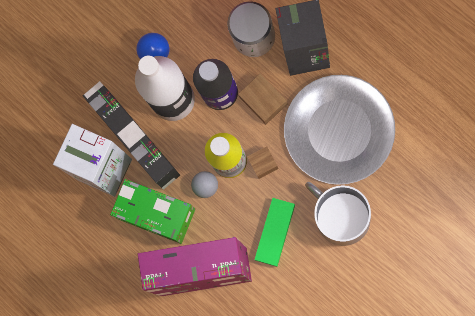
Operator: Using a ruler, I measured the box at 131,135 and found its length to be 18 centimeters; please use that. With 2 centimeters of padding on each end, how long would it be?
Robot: 22 centimeters
